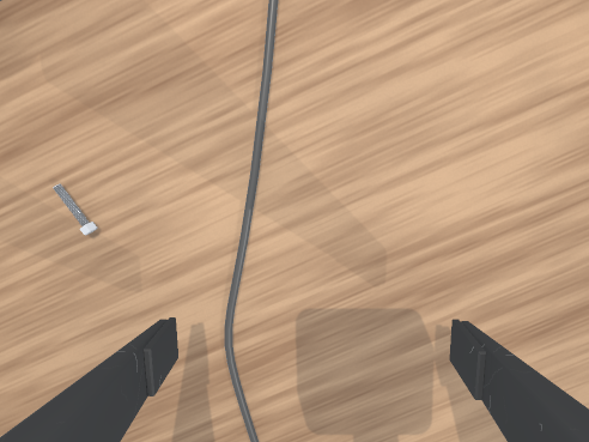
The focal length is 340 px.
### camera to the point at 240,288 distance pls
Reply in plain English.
Roughly 13.4 centimeters from the viewpoint.

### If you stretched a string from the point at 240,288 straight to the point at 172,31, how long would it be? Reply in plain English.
~9.4 centimeters

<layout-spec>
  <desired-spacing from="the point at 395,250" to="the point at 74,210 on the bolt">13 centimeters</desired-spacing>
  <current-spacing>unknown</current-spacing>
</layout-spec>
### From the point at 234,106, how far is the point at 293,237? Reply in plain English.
Straight line: 5.2 centimeters.

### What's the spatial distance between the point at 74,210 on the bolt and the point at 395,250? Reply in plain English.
About 11.8 centimeters apart.

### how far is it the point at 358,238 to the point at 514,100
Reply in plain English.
About 7.4 centimeters, straight-line.

